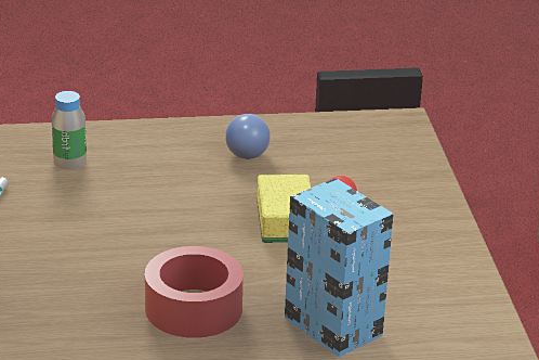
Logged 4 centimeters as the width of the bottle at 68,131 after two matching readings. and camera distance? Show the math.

Real span = 4.0 cm (as stated)
Opposite edges: (52, 130), (84, 130)
Span in the image = 84 - 52 = 32 px
Focal length ≈ 1620 px
Depth = focal length · real span / span in the image = 1620 · 4.0 / 32 = 202.5 cm
